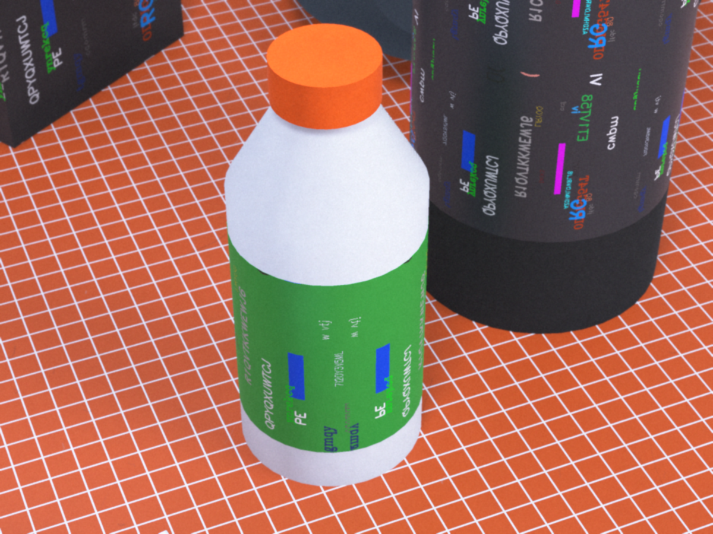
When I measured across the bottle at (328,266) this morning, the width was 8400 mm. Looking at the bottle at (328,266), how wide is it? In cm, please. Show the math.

8400 mm can't be right, so I'll go by the picture.
Depth ~ 43.5 cm
Endpoints: (229, 252), (426, 257)
Apparent size = sqrt((426 - 229)**2 + (257 - 252)**2) = 197 px
Focal length ~ 1570 px
Real size = depth * apparent size / focal length = 43.5 * 197 / 1570 = 5.5 cm
